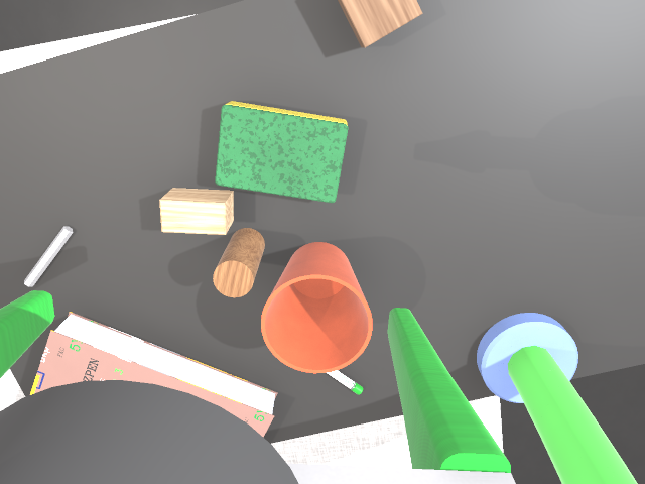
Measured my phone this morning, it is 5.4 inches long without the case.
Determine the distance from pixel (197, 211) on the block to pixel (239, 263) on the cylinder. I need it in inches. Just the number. 2.4
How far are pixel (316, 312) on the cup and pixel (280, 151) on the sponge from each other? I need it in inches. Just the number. 5.8
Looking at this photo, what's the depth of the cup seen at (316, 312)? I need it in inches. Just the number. 18.4
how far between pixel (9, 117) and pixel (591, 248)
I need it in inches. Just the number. 20.1
